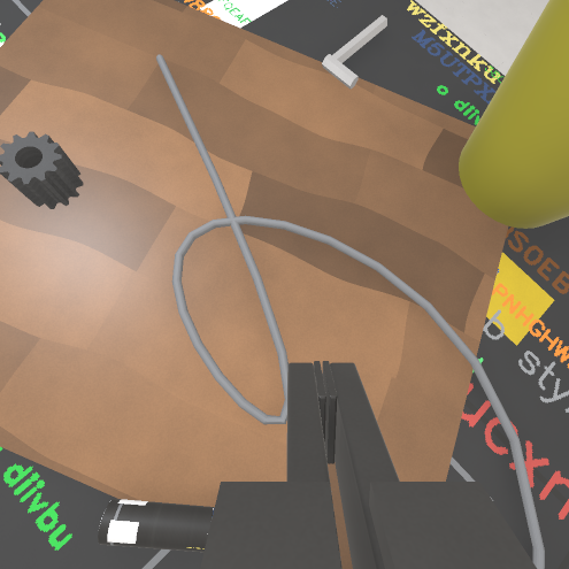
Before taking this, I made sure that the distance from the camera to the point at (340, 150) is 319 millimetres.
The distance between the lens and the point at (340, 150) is 319 millimetres.
